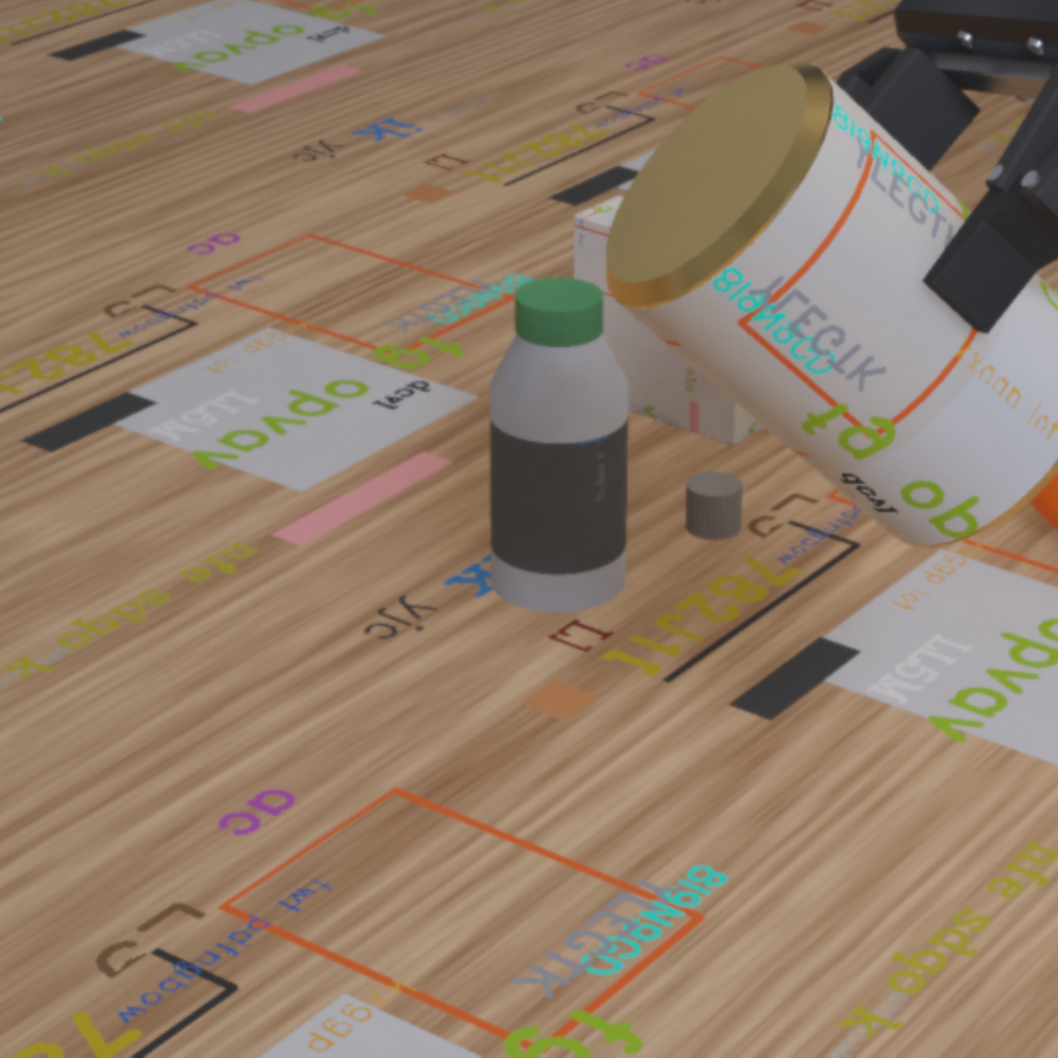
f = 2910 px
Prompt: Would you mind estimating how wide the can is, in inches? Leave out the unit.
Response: 2.8

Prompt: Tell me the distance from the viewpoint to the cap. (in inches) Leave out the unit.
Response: 41.9

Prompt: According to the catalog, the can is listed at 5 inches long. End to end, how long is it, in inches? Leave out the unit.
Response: 5

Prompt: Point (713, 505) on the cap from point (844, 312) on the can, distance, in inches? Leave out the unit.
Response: 15.5

